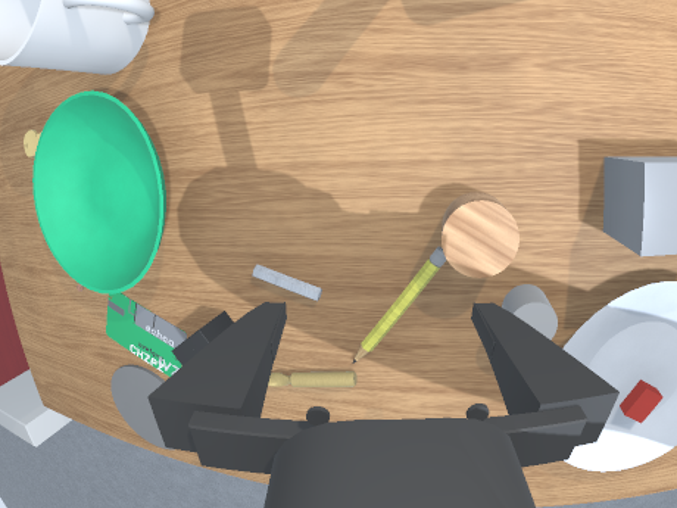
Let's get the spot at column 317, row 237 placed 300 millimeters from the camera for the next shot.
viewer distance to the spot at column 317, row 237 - 257 millimeters
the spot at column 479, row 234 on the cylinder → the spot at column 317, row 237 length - 102 millimeters
